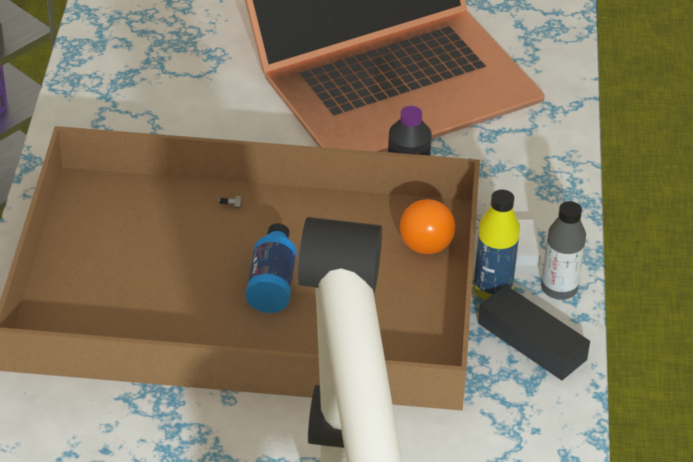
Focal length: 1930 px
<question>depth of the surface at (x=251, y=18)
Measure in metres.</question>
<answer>2.9 metres</answer>
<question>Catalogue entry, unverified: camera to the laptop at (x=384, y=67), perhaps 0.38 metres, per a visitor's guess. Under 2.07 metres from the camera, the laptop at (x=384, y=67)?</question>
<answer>no</answer>
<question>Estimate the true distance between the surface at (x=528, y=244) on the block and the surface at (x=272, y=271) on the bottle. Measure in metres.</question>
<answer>0.37 metres</answer>
